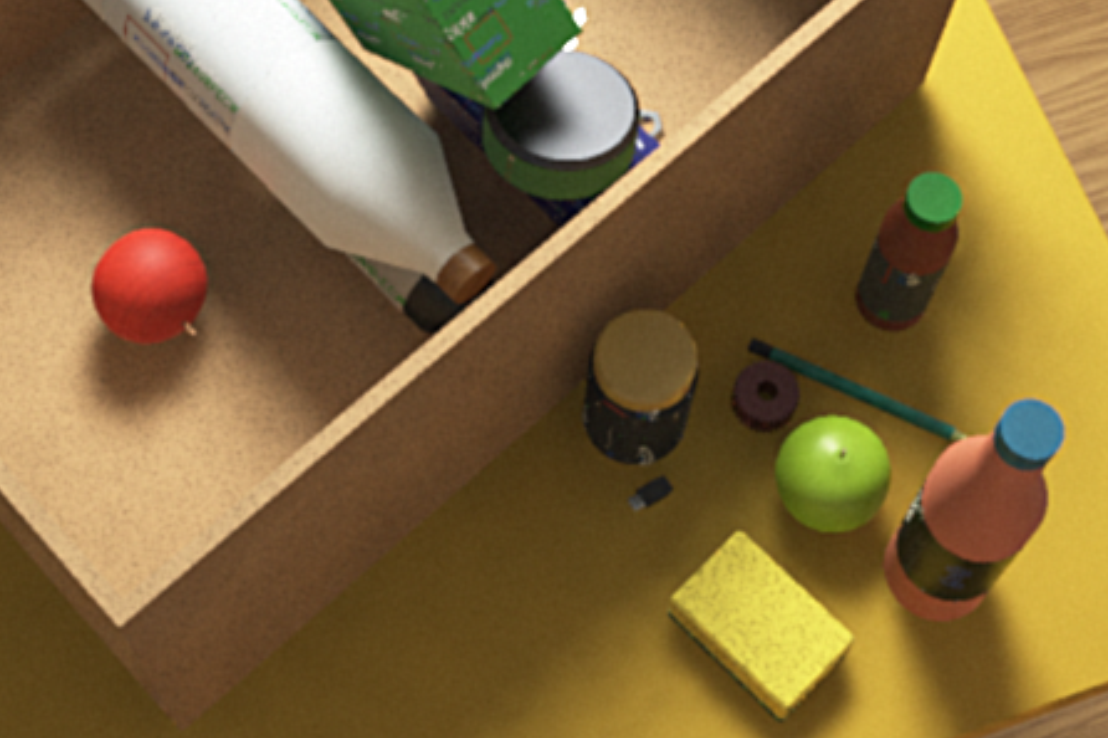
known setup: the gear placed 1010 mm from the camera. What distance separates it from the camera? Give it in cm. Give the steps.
Depth ≈ 101.0 cm, as given
Answer: 101.0 cm
